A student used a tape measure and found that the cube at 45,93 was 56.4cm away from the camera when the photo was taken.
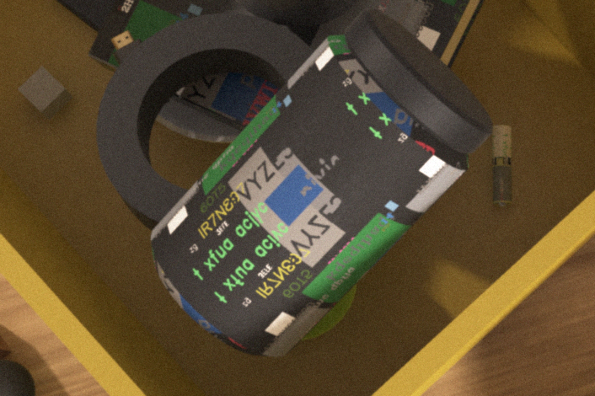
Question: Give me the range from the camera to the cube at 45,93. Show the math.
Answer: Depth = 56.4 cm (as stated)
No estimate is needed, so the answer is 56.4 cm.
